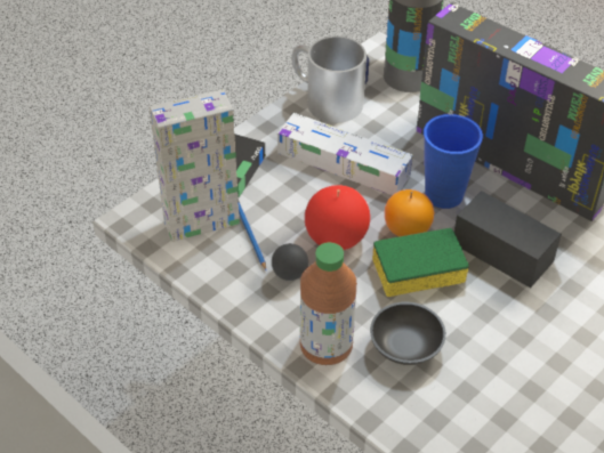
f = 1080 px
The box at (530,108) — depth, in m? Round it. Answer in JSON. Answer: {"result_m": 1.4}
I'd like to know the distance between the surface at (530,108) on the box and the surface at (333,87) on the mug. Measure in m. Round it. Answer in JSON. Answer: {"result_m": 0.3}
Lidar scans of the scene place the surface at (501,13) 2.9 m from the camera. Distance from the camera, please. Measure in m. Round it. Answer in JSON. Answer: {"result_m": 2.9}
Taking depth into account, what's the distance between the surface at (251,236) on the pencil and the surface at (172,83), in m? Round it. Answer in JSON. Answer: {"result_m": 1.4}
